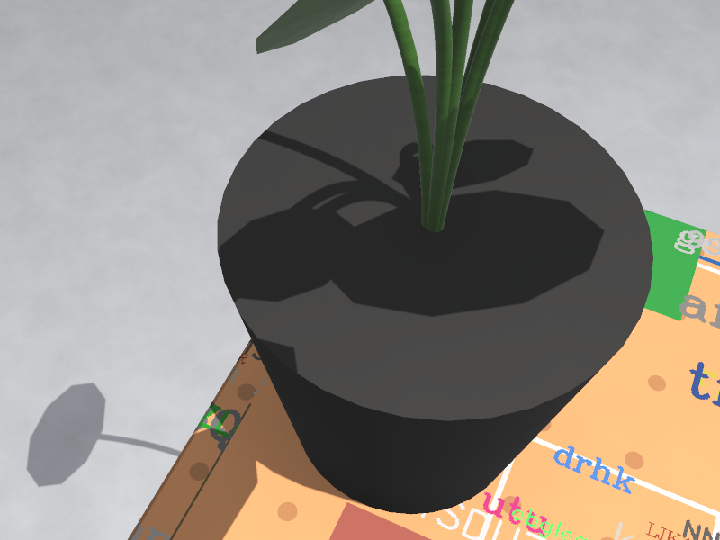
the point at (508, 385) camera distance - 247mm
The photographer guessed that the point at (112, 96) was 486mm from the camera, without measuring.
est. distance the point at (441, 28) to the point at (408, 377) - 95mm
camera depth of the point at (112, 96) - 1398mm
